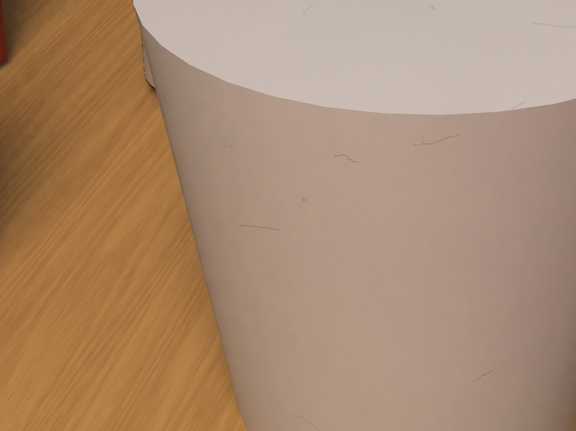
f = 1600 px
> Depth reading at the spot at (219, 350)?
404 millimetres, roughly.
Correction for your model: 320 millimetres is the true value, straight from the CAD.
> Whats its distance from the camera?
From what you told me, 320 millimetres.
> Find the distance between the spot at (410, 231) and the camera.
239 millimetres.
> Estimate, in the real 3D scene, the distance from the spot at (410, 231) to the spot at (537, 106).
Straight line: 28 millimetres.
